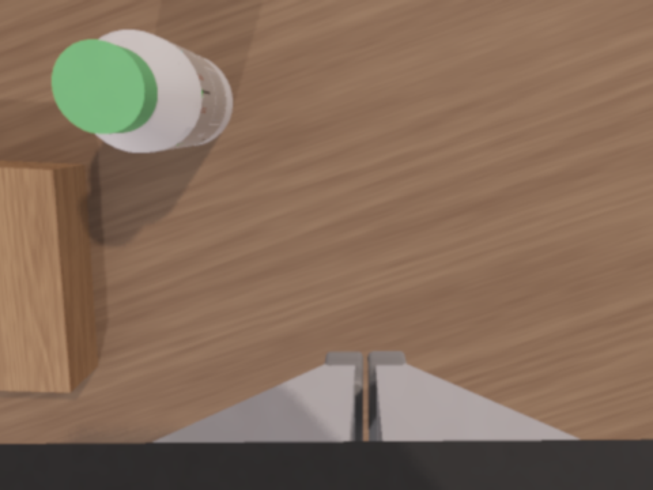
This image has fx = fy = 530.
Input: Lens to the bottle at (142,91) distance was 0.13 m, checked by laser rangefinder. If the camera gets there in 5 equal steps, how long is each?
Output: 0.026 m
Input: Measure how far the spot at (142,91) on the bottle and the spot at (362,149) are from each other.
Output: 0.093 m
